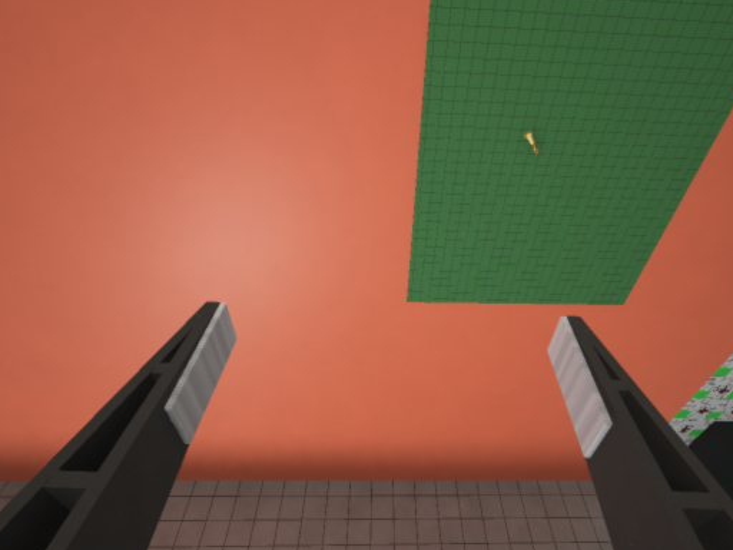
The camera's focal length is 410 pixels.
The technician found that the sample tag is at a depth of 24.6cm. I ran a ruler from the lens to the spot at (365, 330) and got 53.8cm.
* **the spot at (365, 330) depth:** 53.8cm
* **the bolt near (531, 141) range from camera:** 36.6cm
